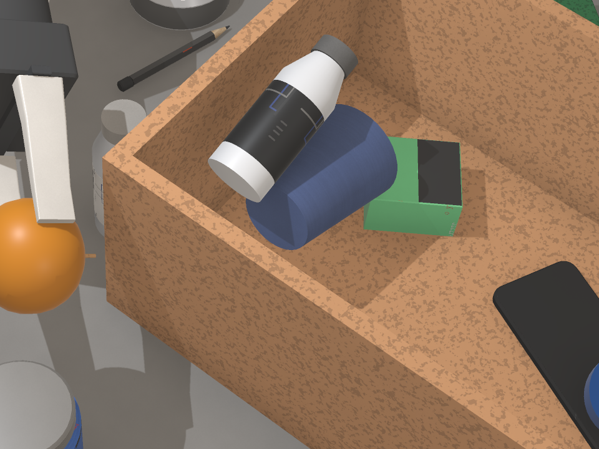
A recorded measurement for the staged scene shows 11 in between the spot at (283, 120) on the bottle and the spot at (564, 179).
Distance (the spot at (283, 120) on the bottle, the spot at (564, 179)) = 11 in
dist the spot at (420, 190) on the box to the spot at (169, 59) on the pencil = 10 in
